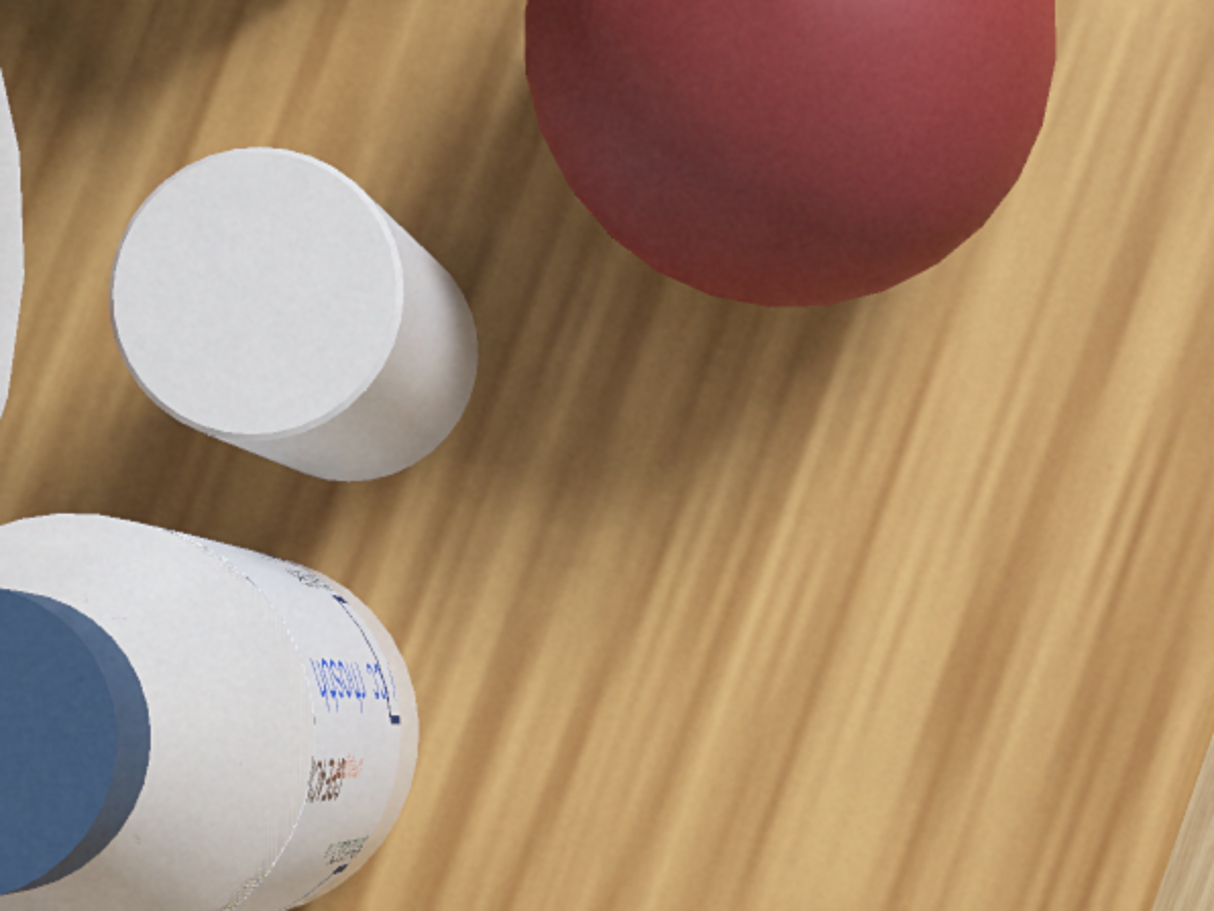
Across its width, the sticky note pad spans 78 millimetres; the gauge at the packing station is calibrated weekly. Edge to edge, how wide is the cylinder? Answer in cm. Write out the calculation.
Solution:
Distance ≈ 35.2 cm
Edge pixels: (192, 426), (390, 218)
Size in pixels = sqrt((390 - 192)^2 + (426 - 218)^2) = 287 px
Focal length ≈ 3040 px
Real size = distance * size in pixels / focal length = 35.2 * 287 / 3040 = 3.3 cm
